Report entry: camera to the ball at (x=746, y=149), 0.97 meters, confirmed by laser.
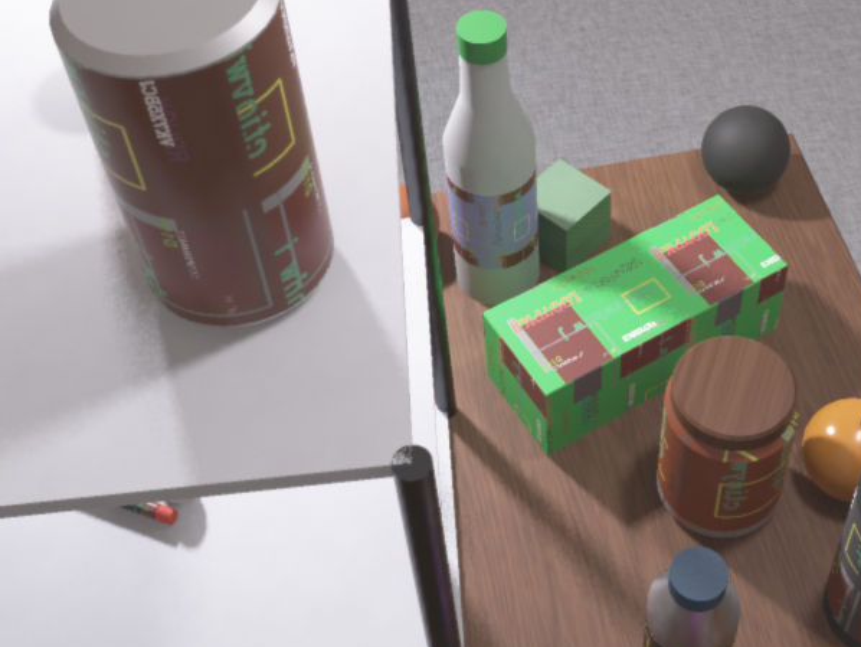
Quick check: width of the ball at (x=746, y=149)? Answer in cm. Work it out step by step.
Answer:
Distance ≈ 97.0 cm (given)
Endpoints: (701, 149), (789, 149)
Span in the image = 789 − 701 = 88 px
Focal length ≈ 1310 px
Physical span = distance × span in the image / focal length = 97.0 × 88 / 1310 = 6.5 cm
